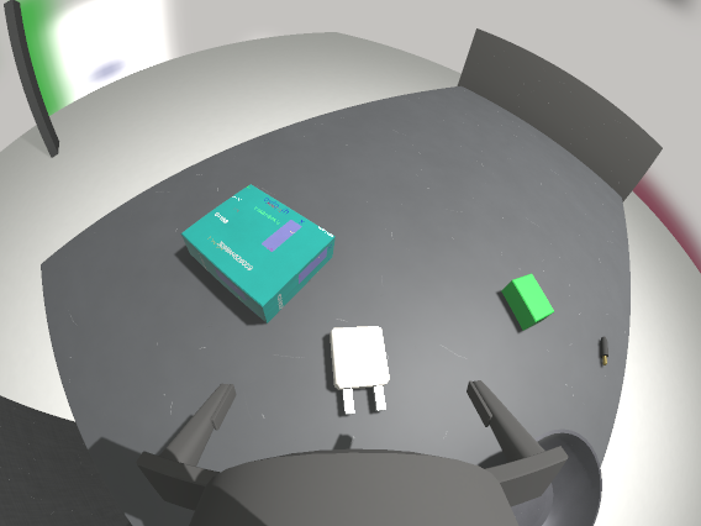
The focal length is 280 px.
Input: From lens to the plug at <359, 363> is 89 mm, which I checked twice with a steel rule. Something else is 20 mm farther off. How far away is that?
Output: 109 mm.
